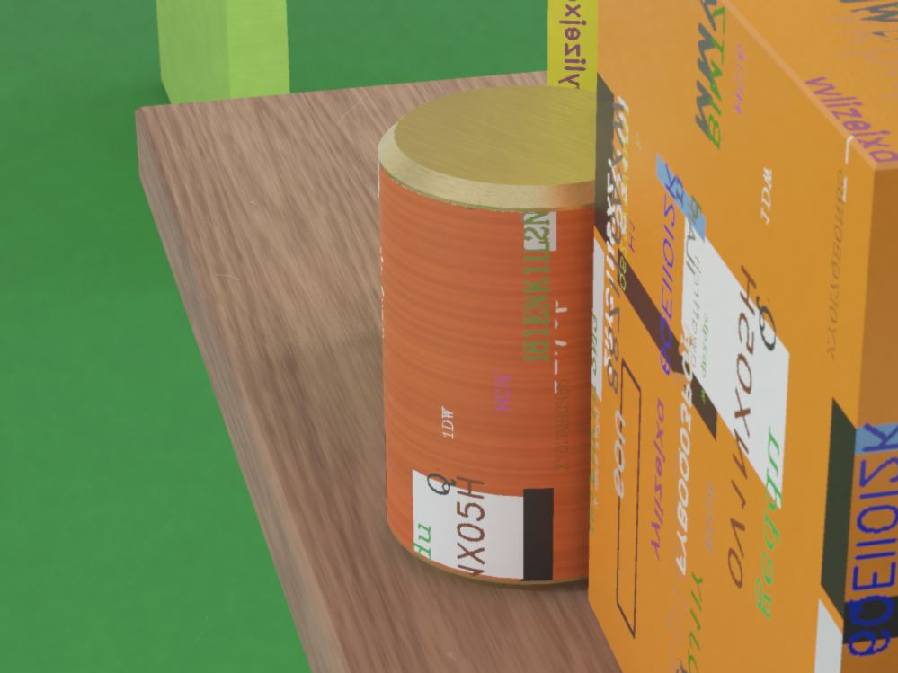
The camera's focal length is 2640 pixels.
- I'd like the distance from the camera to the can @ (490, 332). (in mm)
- approx. 627 millimetres
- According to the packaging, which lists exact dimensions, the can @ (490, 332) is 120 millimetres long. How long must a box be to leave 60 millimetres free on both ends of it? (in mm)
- 240 millimetres
